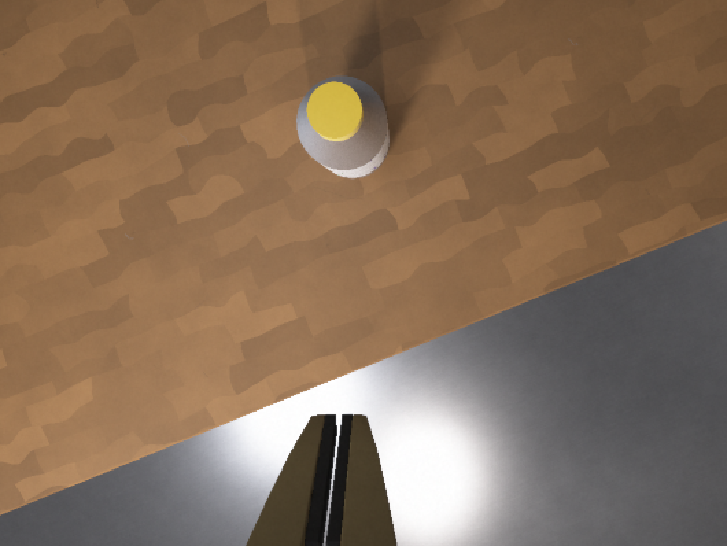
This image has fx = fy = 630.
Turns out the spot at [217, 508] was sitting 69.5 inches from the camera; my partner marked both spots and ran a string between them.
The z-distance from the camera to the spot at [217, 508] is 69.5 inches.
